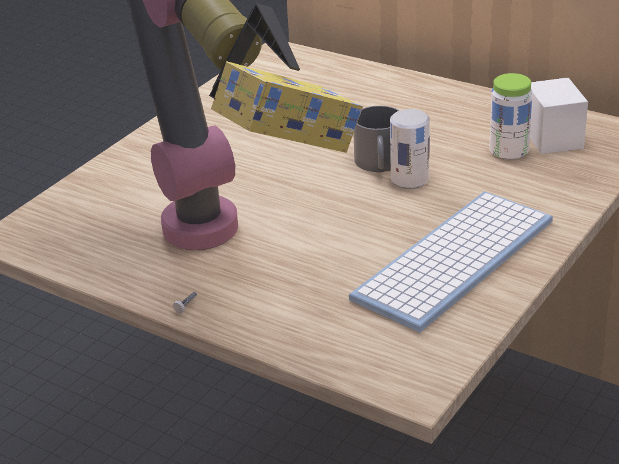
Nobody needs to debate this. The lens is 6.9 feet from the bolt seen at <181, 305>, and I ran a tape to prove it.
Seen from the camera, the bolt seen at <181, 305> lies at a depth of 6.9 feet.
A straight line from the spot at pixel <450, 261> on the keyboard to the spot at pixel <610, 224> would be 2.8 feet long.
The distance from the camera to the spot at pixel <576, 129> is 8.2 feet.
